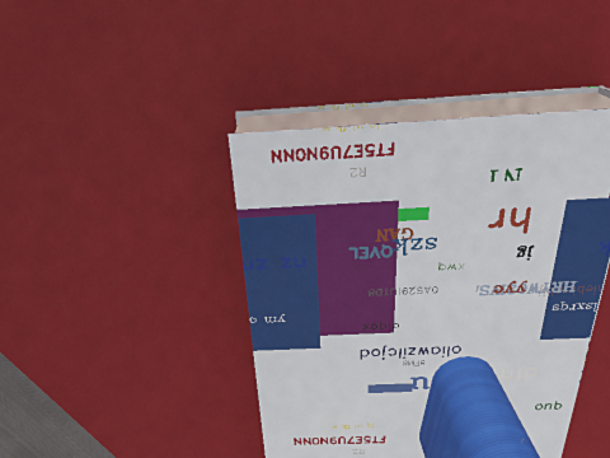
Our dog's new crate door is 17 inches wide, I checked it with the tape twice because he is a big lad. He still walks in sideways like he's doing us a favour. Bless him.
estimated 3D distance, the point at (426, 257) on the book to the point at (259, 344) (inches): 3.1
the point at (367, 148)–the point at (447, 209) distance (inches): 1.5
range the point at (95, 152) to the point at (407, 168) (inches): 4.9
